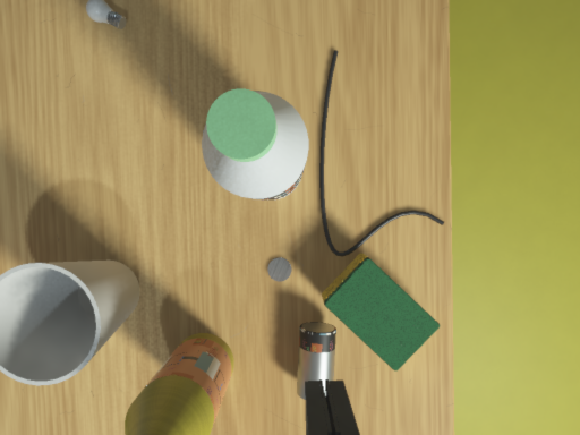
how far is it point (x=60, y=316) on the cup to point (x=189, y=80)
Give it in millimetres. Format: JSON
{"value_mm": 239}
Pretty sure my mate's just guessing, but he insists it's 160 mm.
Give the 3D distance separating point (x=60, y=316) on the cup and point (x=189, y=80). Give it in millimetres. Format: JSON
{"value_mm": 239}
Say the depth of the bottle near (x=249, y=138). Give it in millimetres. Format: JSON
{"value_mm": 171}
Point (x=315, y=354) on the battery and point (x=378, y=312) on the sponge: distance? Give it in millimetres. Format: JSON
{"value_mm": 66}
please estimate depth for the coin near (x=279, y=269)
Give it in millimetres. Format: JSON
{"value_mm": 372}
